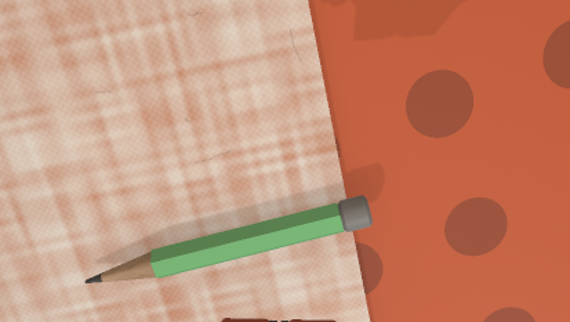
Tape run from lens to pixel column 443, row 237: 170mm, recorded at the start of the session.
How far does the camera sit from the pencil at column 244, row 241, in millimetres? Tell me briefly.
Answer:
The camera is 158 millimeters from the pencil at column 244, row 241.
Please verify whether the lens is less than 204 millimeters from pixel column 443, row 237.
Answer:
Yes
